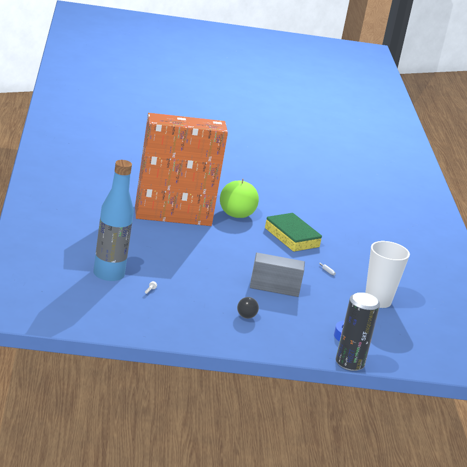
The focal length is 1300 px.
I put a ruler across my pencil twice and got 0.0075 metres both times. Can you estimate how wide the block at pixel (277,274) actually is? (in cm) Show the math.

Depth ≈ 246.7 cm
Edge pixels: (253, 270), (302, 279)
Size in the image = √((302 − 253)² + (279 − 270)²) = 50 px
Actual size = depth × size in the image / focal length = 246.7 × 50 / 1300 = 9.5 cm
